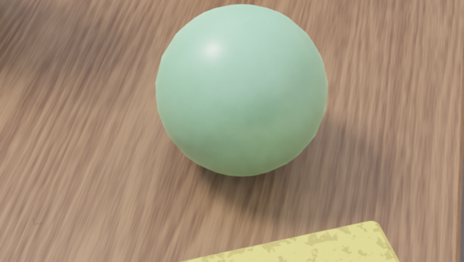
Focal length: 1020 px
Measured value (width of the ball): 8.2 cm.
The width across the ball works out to 8.2 cm.
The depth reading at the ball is 46.3 cm.
